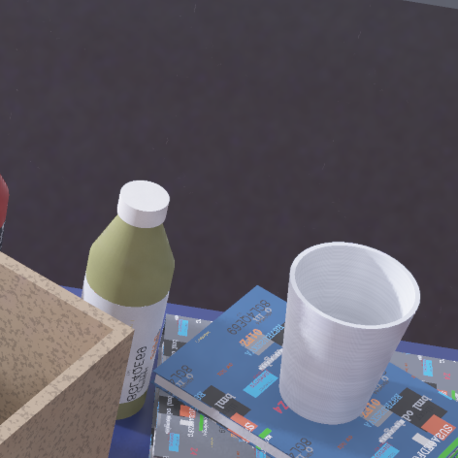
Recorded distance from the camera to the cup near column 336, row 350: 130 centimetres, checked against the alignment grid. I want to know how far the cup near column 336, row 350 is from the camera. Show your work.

Depth = 130.0 cm, as given
So the depth is 130.0 cm.
